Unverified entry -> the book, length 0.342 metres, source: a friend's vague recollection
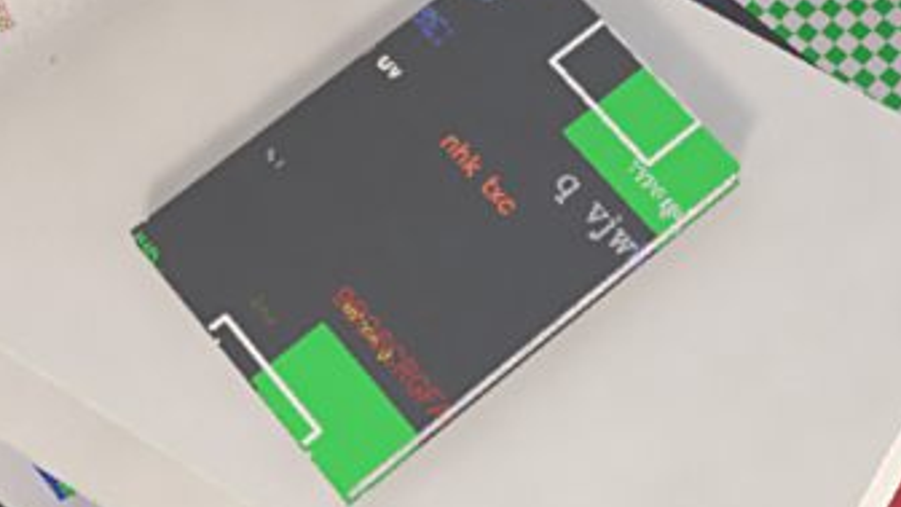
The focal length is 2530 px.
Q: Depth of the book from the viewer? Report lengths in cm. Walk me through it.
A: True size ≈ 18.0 cm
Edge pixels: (239, 368), (630, 49)
Size in the image = sqrt((630 - 239)^2 + (368 - 49)^2) = 505 px
Depth = focal length * true size / size in the image = 2530 * 18.0 / 505 = 90.2 cm
